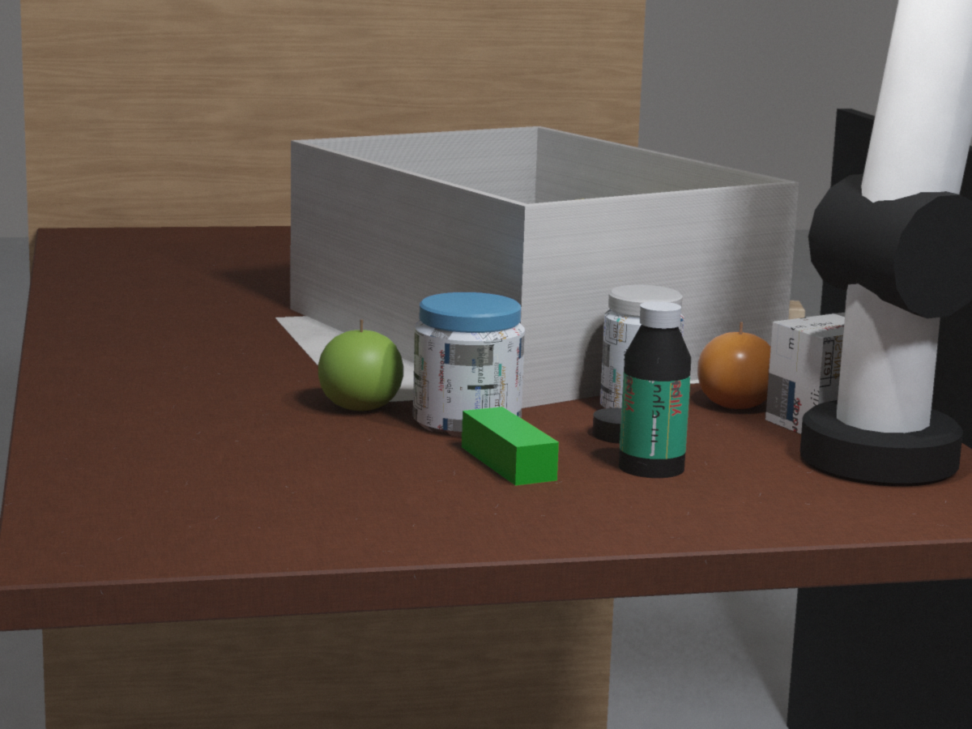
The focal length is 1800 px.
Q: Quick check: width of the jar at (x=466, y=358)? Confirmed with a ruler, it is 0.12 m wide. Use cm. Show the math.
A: Real size ~ 12.0 cm, as given
Answer: 12.0 cm
